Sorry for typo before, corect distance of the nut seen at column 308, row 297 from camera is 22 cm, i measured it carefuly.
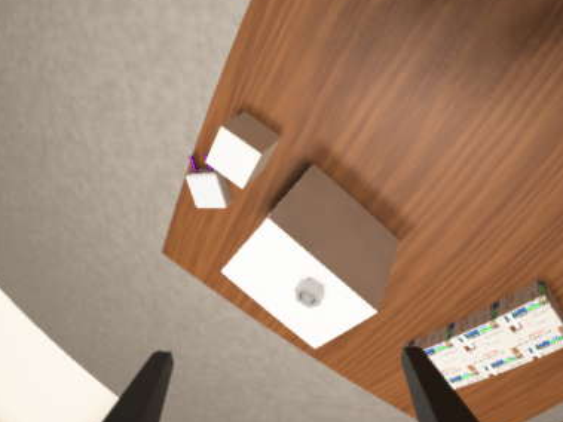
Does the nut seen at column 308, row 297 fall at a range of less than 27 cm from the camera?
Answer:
Yes.
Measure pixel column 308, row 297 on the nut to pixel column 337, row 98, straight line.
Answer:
About 12 cm.
